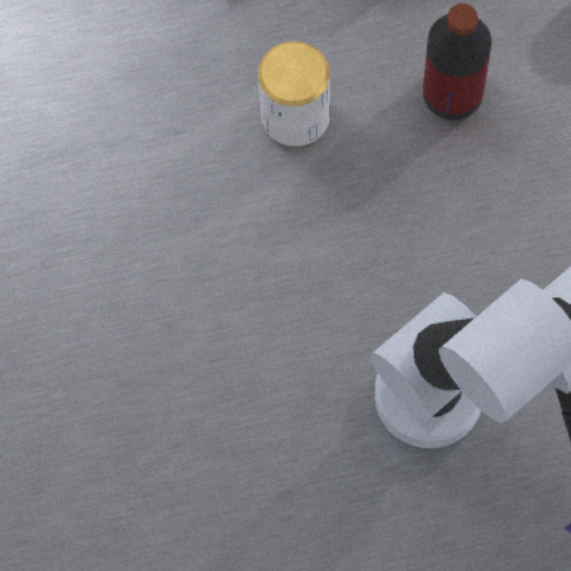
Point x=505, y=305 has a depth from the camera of 1.69 m.
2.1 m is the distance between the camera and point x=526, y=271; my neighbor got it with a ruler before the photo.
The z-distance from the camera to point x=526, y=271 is 2.1 m.
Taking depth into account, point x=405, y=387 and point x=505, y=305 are 0.24 m apart.
